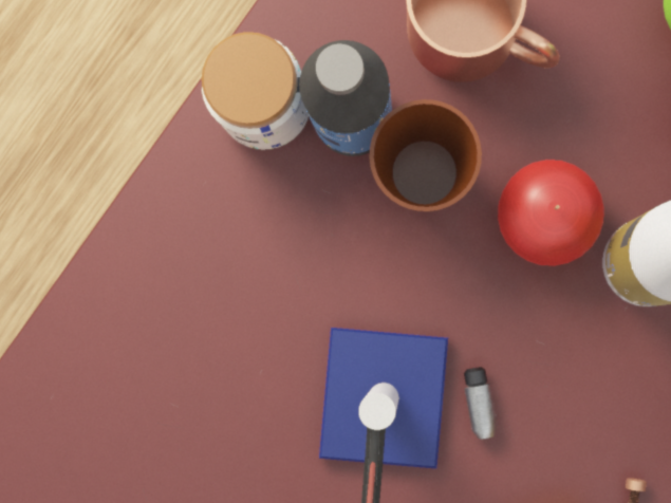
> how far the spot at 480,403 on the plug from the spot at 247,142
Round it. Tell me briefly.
Around 26 centimetres, point to point.
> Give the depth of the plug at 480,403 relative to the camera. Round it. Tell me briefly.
Looks like 96 centimetres.
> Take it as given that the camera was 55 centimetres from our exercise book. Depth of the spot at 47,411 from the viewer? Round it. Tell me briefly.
About 100 centimetres from the camera.
